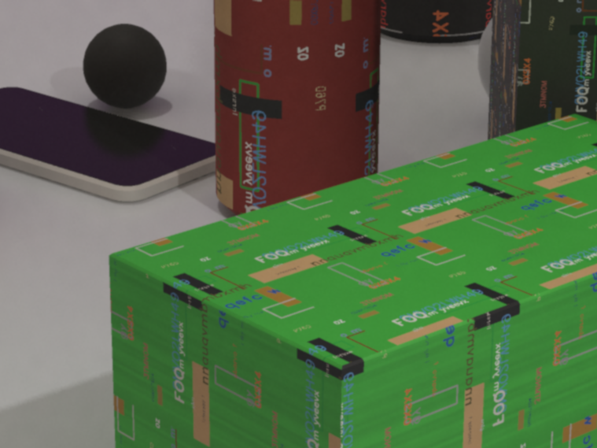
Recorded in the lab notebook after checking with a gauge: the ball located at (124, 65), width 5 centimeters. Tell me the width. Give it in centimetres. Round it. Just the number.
5
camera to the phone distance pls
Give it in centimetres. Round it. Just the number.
125
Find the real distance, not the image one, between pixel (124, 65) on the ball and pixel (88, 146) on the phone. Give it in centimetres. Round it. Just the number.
8
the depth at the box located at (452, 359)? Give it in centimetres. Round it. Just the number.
78
